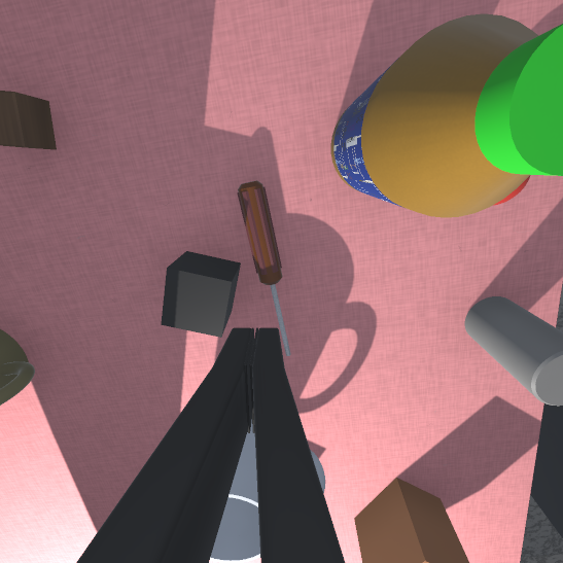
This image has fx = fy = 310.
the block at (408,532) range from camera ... 27.7 cm.
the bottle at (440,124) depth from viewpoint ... 8.9 cm.
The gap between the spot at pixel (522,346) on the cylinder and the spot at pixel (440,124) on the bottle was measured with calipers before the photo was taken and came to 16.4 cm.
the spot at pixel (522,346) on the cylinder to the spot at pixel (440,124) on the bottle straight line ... 16.4 cm.
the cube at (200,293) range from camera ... 19.6 cm.
